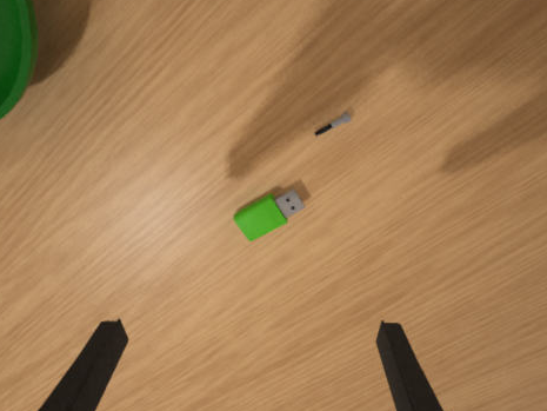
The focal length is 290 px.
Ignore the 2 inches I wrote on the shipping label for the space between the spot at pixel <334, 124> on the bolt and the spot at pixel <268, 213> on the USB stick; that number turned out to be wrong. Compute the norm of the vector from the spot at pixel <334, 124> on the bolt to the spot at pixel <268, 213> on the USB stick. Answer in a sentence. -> The 3D distance between the spot at pixel <334, 124> on the bolt and the spot at pixel <268, 213> on the USB stick comes to 2.1 inches.
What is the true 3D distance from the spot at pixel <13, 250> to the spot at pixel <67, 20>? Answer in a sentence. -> A straight line from the spot at pixel <13, 250> to the spot at pixel <67, 20> would be 5.1 inches long.
